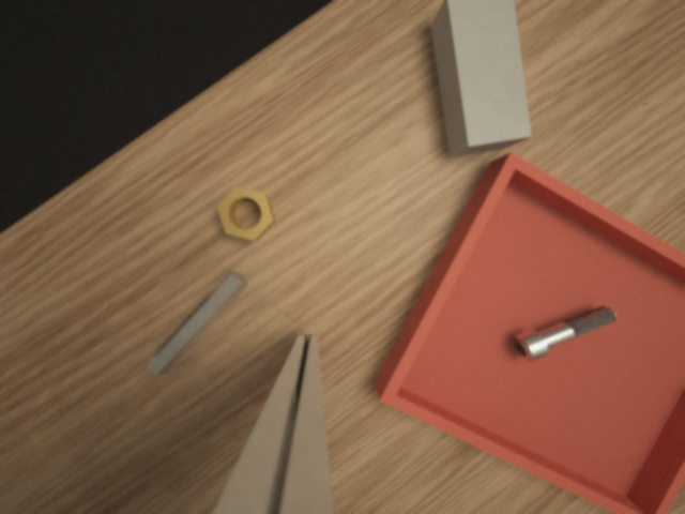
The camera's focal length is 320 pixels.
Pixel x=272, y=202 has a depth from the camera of 13.6 cm.
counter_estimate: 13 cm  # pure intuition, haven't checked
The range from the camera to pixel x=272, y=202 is 13.6 cm.
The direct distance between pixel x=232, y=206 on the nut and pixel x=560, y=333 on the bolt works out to 14.8 cm.
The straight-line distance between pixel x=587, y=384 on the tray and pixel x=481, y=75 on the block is 14.6 cm.
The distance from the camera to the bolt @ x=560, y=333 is 13.5 cm.
